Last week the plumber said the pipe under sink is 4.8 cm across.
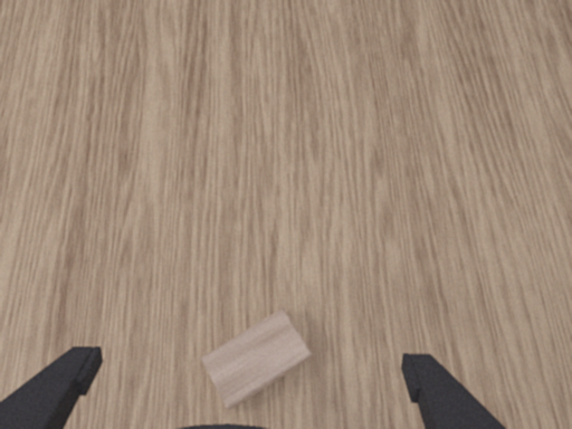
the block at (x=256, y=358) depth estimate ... 21.2 cm
